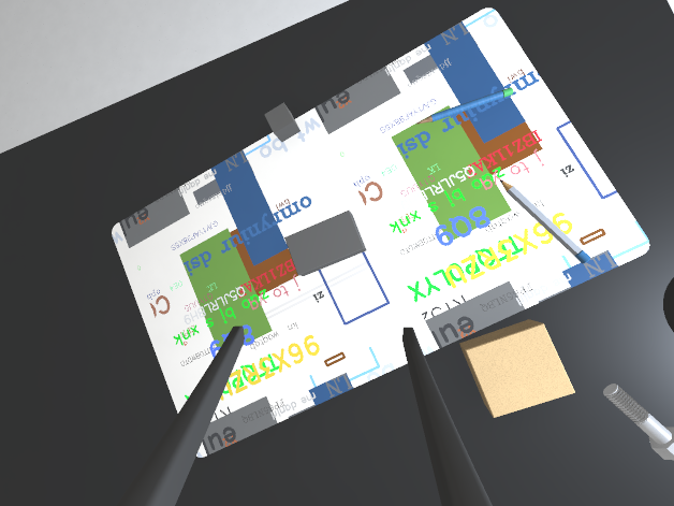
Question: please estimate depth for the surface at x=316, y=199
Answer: approximately 434 mm

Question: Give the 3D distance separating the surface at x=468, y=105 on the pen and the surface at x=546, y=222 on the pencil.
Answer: approximately 153 mm

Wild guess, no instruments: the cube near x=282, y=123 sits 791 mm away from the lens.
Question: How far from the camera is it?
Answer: approximately 422 mm

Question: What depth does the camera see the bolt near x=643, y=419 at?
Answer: approximately 335 mm

